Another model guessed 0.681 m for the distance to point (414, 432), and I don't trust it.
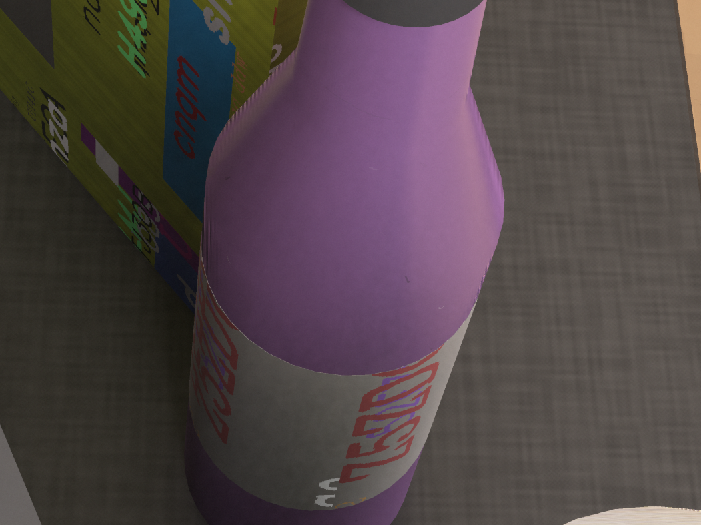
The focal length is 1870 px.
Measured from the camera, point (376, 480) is 0.437 m away.
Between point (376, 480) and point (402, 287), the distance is 0.095 m.
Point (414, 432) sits 0.425 m from the camera.
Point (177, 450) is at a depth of 0.49 m.
